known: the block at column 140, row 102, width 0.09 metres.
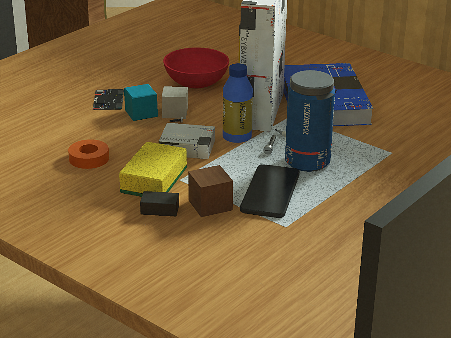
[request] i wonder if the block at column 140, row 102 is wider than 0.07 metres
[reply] yep
